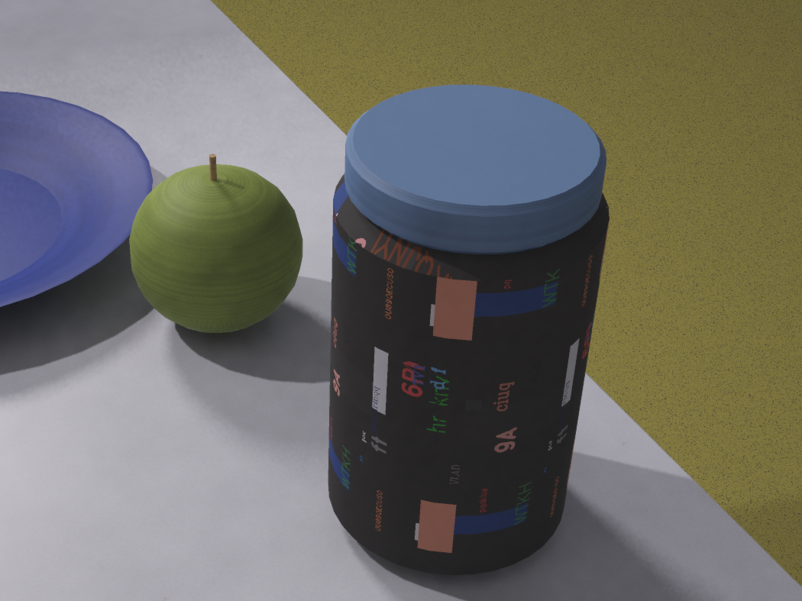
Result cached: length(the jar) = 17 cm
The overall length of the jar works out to 17 cm.
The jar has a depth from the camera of 42 cm.
